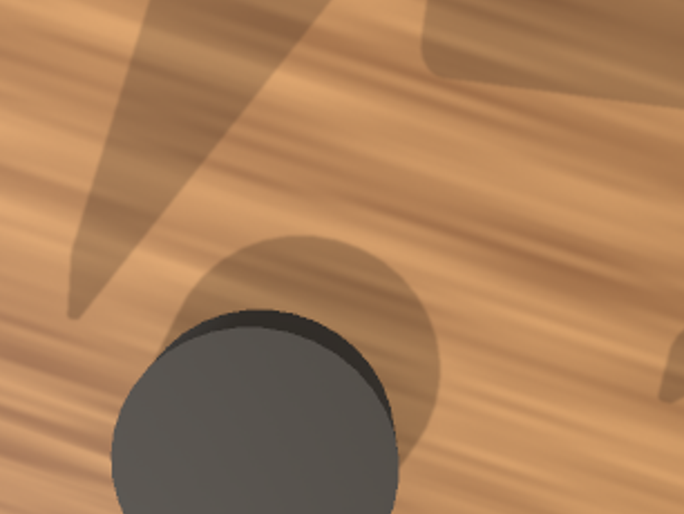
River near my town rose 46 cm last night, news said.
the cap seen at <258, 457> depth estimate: 14 cm
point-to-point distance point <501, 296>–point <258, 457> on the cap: 5.2 cm
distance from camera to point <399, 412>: 15.4 cm
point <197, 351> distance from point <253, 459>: 2.1 cm
